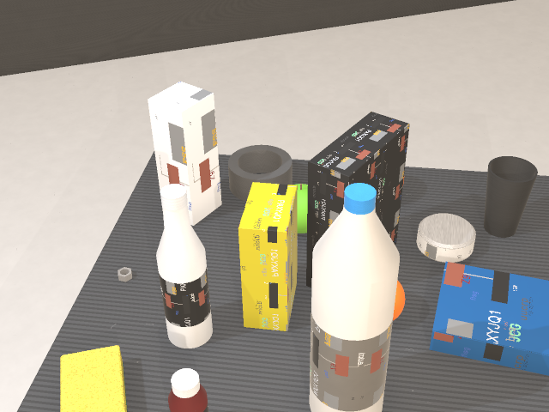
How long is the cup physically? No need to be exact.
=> Roughly 0.13 meters at its longest.
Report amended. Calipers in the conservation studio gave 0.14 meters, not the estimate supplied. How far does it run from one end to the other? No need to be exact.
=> It's 0.14 meters.
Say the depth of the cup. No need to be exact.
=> 1.17 meters from the camera.
